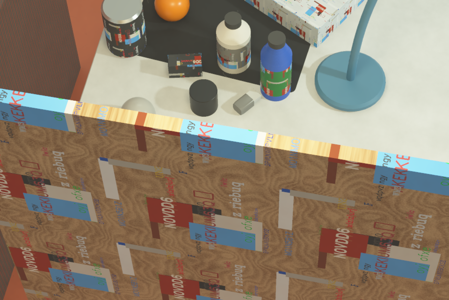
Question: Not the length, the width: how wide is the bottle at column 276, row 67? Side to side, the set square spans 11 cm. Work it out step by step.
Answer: Distance: about 203.3 cm
Endpoints: (260, 65), (291, 66)
Apparent size = sqrt((291 - 260)^2 + (66 - 65)^2) = 31 px
Focal length: about 1180 px
True size = distance * apparent size / focal length = 203.3 * 31 / 1180 = 5.3 cm
